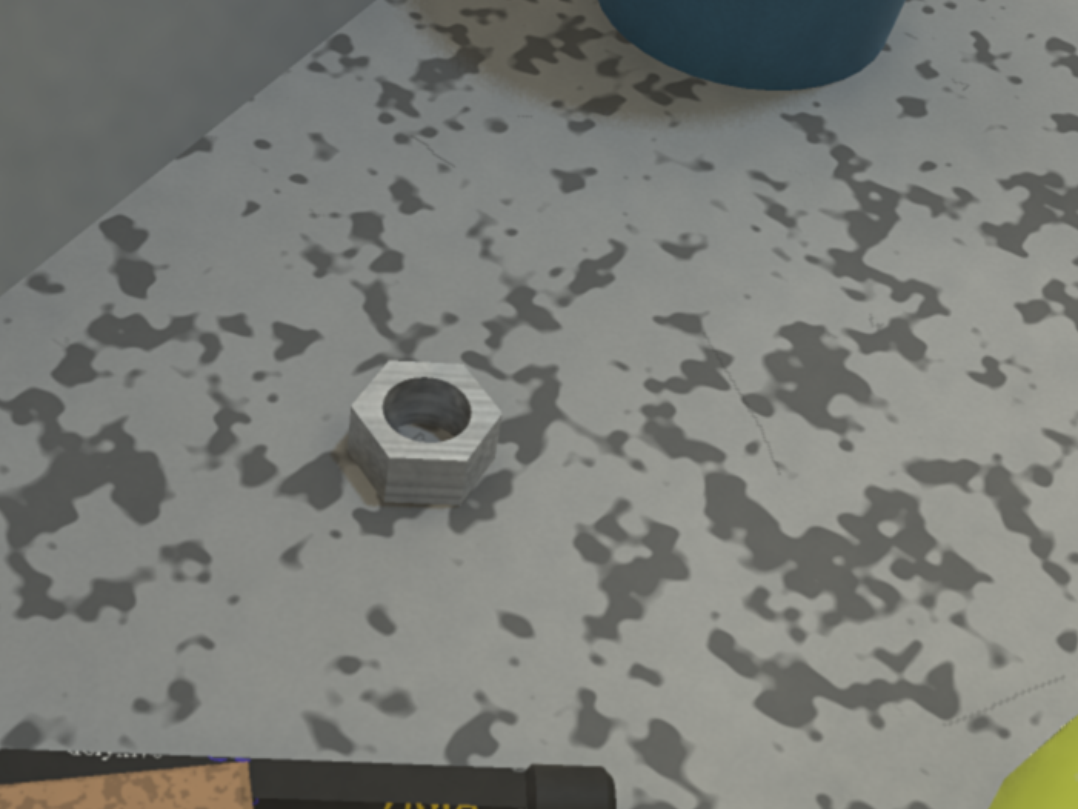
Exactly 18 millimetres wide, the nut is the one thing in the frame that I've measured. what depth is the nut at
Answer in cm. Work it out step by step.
Real size ≈ 1.8 cm (as stated)
Opposite edges: (350, 429), (497, 436)
Apparent size = √((497 - 350)² + (436 - 429)²) = 147 px
Focal length ≈ 1920 px
Depth = focal length · real size / apparent size = 1920 · 1.8 / 147 = 23.5 cm
